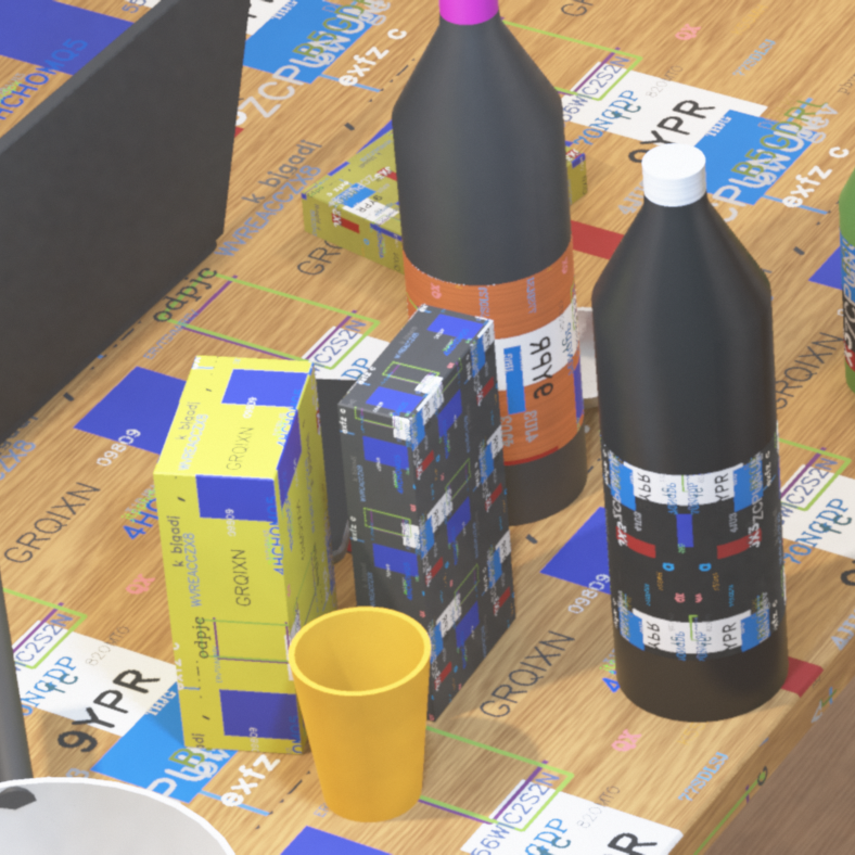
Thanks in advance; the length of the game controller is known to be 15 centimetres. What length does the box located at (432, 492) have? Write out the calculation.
Depth ≈ 327.3 cm
Edge pixels: (411, 317), (442, 712)
Span in the image = √((442 − 411)² + (712 − 317)²) = 396 px
Focal length ≈ 6510 px
True span = depth × span in the image ÷ focal length = 327.3 × 396 ÷ 6510 = 19.9 cm
